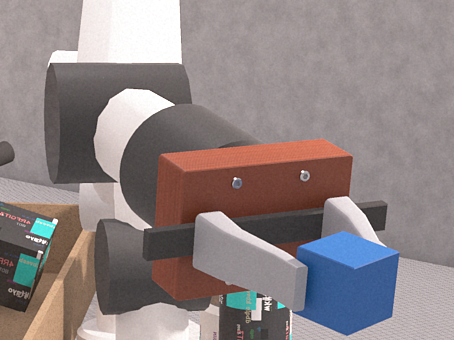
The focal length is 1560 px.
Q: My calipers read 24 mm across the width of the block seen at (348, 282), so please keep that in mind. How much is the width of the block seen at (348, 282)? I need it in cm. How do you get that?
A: Actual size ~ 2.4 cm (your figure)
Answer: 2.4 cm
